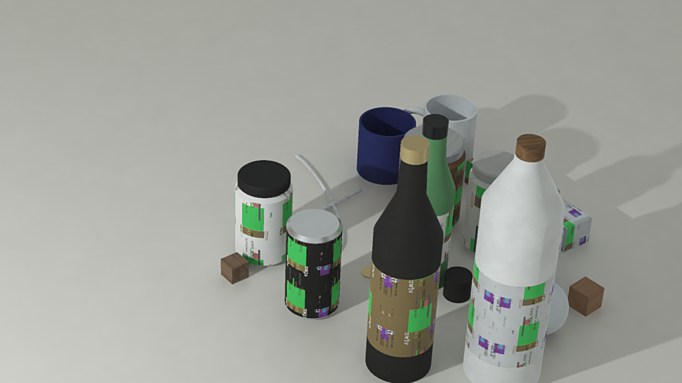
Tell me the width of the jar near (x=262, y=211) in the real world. Around 0.07 meters.
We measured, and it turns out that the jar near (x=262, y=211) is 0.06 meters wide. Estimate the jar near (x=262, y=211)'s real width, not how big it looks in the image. 0.06 meters.
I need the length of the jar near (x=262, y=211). Around 0.12 meters.
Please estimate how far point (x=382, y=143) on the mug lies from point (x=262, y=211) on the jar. Around 0.21 meters.
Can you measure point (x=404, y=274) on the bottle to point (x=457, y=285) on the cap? Around 0.18 meters.
